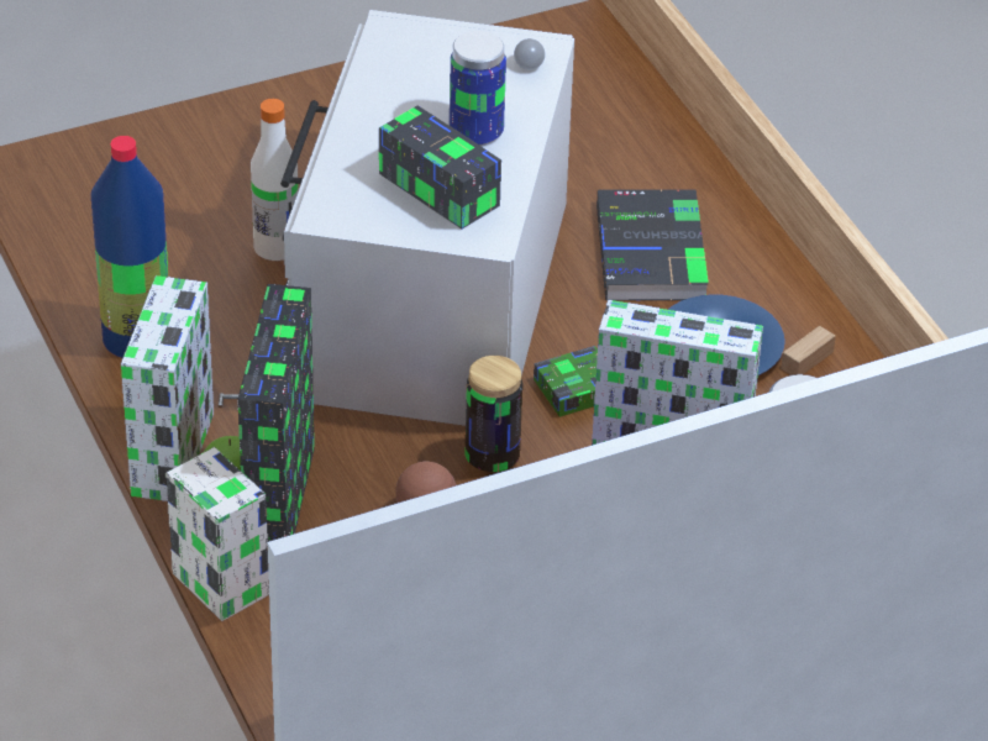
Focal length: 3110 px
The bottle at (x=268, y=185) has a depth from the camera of 3.97 m.
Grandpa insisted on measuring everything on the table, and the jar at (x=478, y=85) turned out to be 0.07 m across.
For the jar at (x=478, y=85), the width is 0.07 m.
